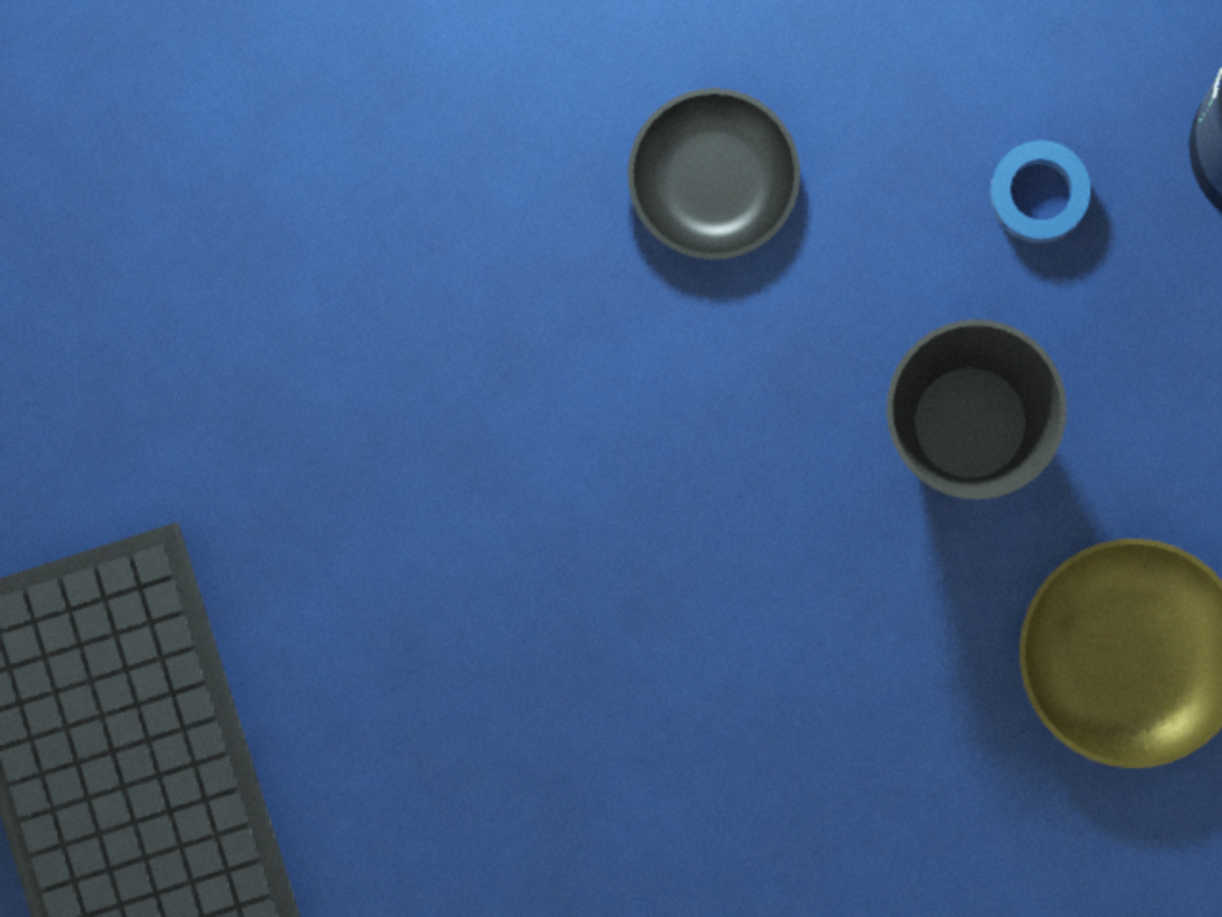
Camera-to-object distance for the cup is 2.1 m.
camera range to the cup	2.1 m
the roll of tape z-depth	2.09 m
